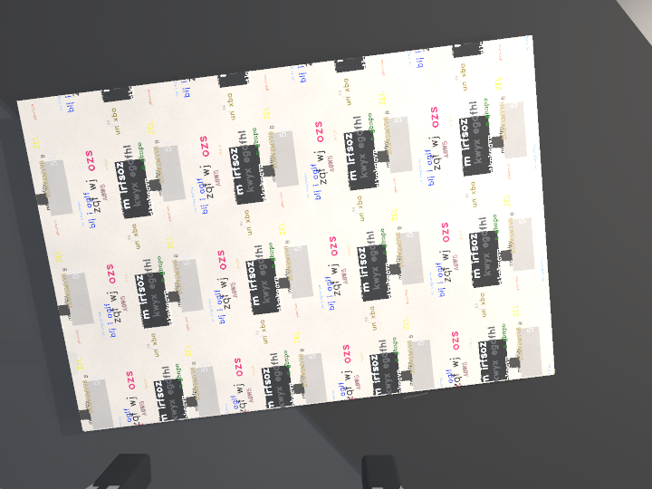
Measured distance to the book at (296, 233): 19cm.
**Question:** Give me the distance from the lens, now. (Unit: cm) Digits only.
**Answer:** 19

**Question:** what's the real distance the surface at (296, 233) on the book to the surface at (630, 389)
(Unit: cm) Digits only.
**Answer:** 19

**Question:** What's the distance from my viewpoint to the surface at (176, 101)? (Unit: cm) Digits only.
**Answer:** 18

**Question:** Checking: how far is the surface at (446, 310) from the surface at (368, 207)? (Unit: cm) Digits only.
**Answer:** 6

